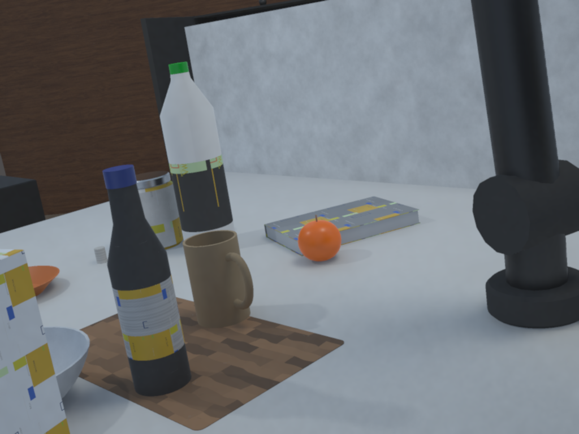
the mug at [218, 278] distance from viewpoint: 34 inches
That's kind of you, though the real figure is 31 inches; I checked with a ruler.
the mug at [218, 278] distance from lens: 31 inches
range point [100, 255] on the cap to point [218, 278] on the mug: 16 inches
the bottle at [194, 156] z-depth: 41 inches
